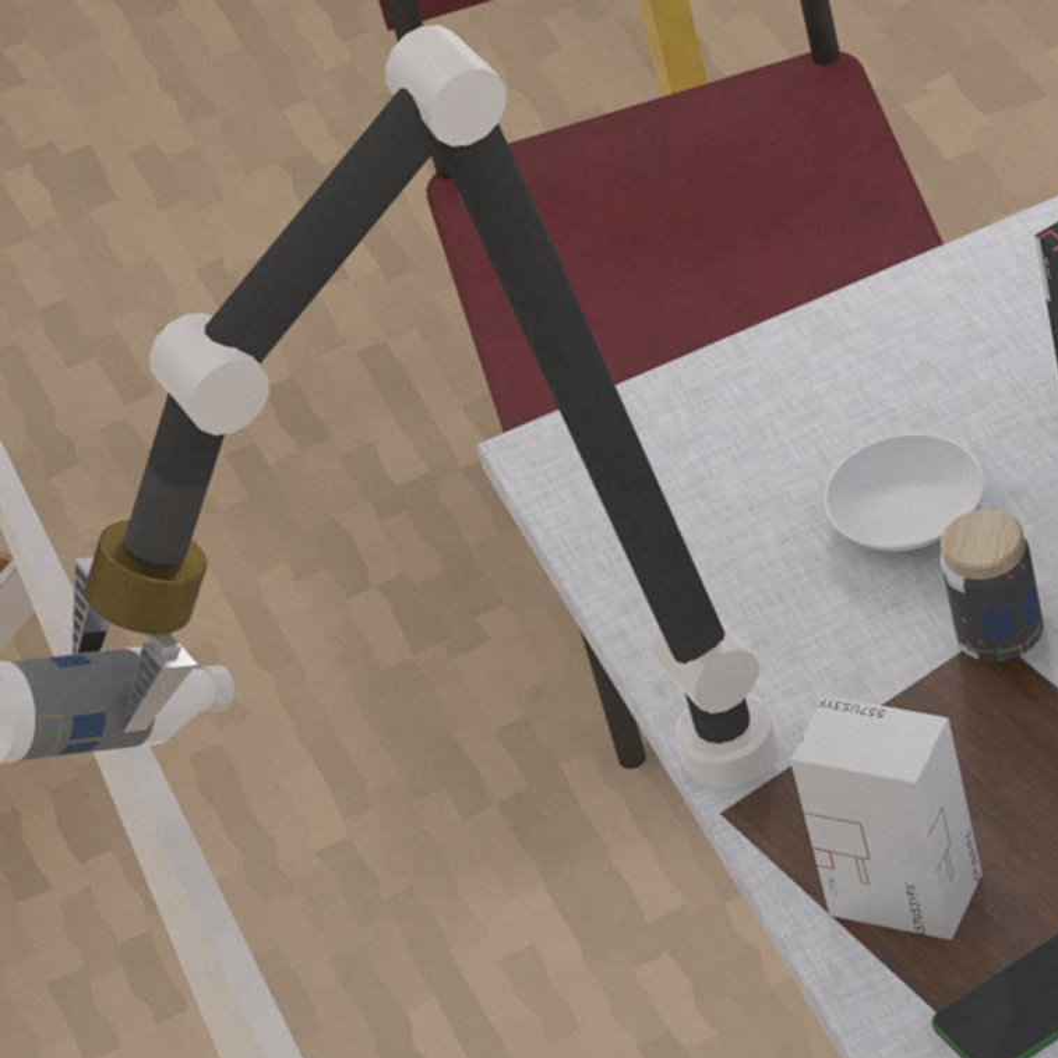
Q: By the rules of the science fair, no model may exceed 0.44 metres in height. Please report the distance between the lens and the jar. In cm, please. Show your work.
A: Actual size ≈ 6.3 cm
Opposite edges: (948, 593), (1034, 576)
Apparent size = √((1034 - 948)² + (593 - 576)²) = 88 px
Focal length ≈ 4600 px
Depth = focal length · actual size / apparent size = 4600 · 6.3 / 88 = 329.3 cm
